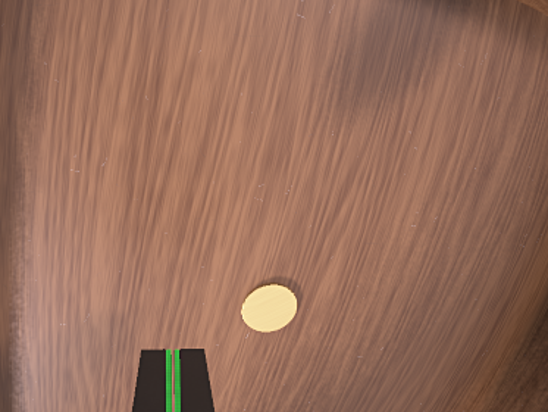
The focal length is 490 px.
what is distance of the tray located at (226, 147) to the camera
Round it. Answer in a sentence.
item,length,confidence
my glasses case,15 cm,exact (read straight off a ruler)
The distance between the lens and the tray located at (226, 147) is 16 cm.
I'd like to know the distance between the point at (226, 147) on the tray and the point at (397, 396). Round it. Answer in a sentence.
The vector from the point at (226, 147) on the tray to the point at (397, 396) has a length of 15 cm.
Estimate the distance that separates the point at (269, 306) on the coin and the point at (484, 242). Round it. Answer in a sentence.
The straight-line distance between the point at (269, 306) on the coin and the point at (484, 242) is 10 cm.
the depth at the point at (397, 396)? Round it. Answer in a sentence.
Along the camera's viewing axis, the point at (397, 396) is 23 cm out.
